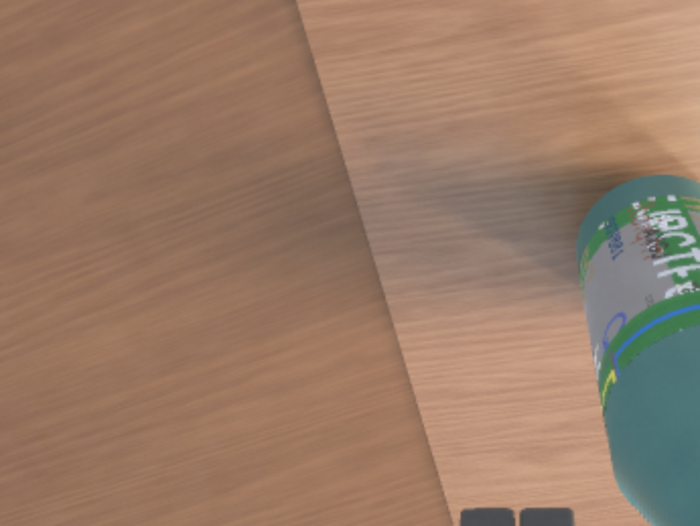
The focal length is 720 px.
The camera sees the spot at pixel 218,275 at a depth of 25.7 cm.
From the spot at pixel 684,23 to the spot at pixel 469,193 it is 8.1 cm.
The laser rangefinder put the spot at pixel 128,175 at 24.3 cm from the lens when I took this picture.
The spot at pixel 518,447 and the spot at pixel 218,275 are 12.6 cm apart.
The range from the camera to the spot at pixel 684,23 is 18.2 cm.
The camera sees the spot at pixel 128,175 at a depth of 24.3 cm.
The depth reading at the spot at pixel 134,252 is 25.8 cm.
